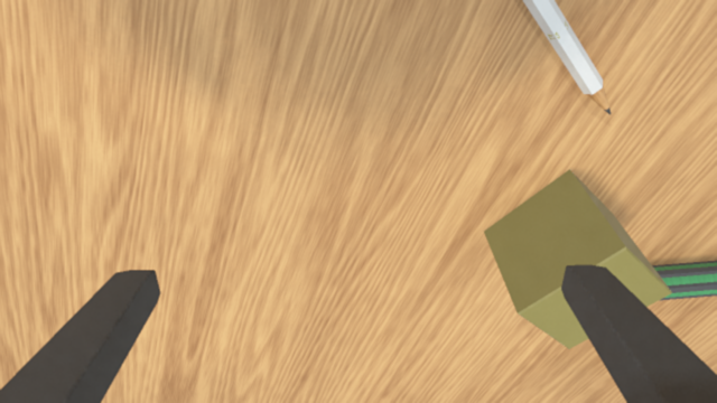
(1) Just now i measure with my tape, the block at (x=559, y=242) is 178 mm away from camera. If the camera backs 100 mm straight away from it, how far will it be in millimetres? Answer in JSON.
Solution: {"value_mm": 278}
